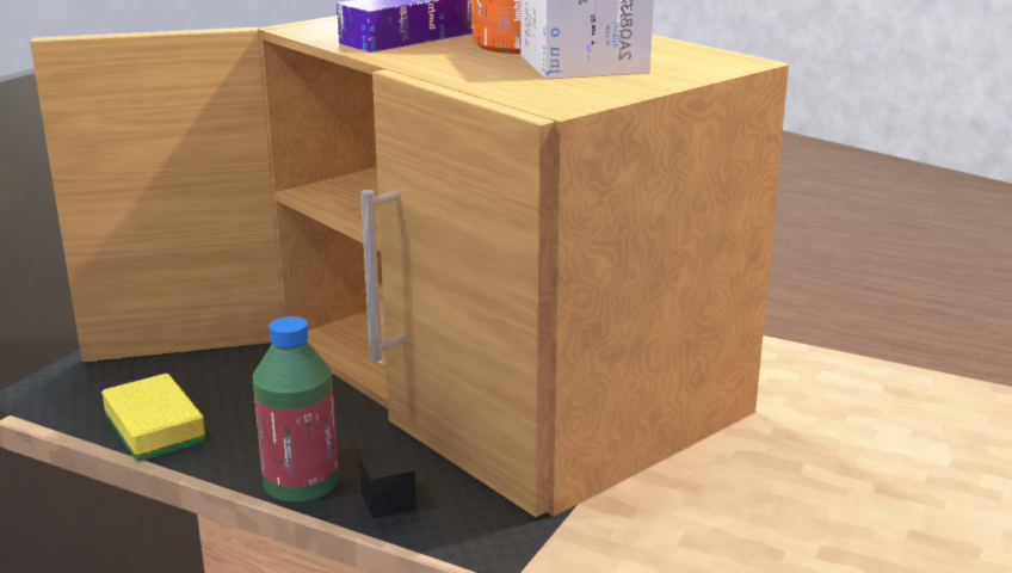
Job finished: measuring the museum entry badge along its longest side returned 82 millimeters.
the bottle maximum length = 155 millimeters
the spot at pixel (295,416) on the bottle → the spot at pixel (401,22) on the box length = 356 millimeters
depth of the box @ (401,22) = 1045 millimeters
